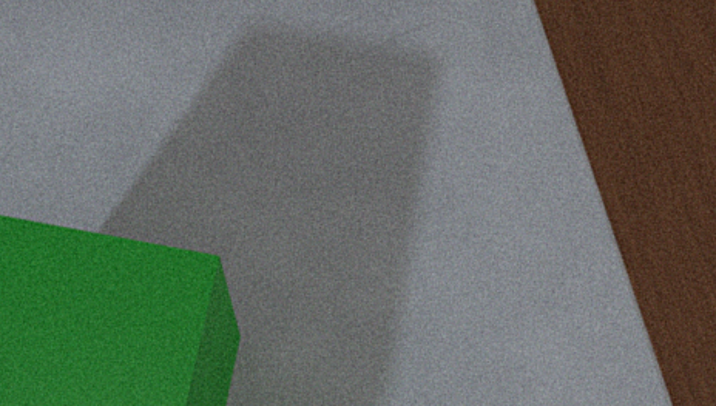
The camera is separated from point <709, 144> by 1251 mm.
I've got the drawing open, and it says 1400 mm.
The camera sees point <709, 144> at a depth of 1400 mm.
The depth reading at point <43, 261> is 173 mm.
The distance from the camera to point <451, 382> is 254 mm.
